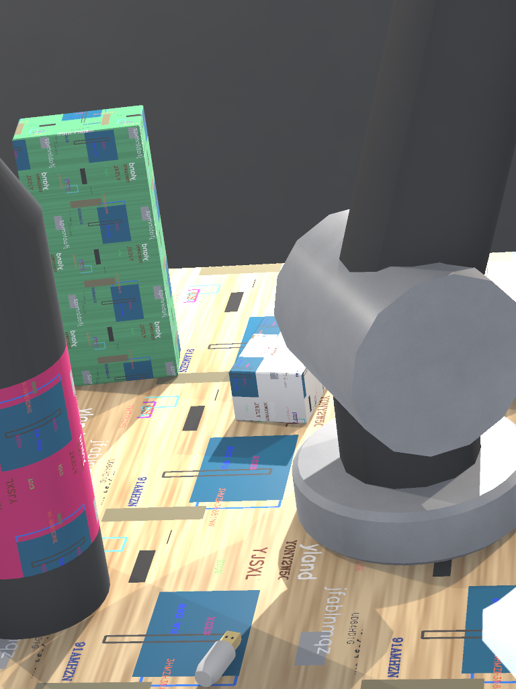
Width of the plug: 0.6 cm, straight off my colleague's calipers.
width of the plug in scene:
0.6 cm.
